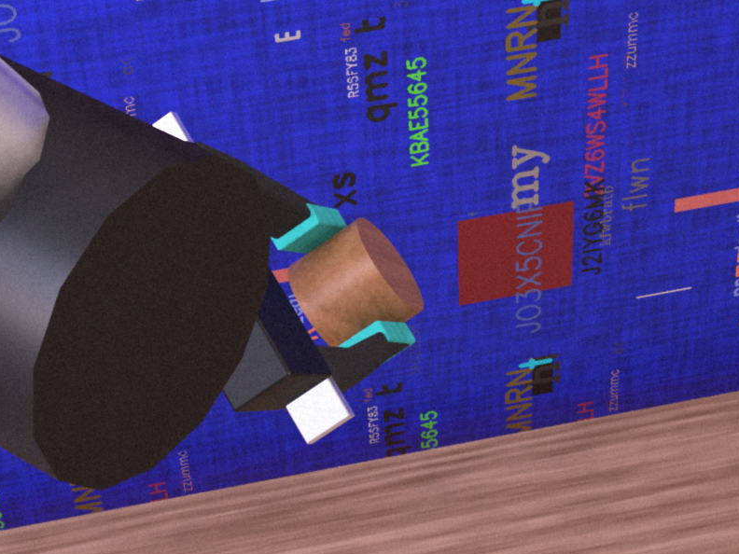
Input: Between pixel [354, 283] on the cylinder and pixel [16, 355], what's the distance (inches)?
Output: Estimated: 13.1 inches.
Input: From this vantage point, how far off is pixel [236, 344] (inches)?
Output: About 25 inches from the camera.
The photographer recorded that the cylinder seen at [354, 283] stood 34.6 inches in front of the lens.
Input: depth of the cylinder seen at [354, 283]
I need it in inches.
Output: That's 34.6 inches.
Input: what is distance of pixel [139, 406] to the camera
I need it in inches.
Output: 23.8 inches.
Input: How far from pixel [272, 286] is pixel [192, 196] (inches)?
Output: Straight line: 7.2 inches.
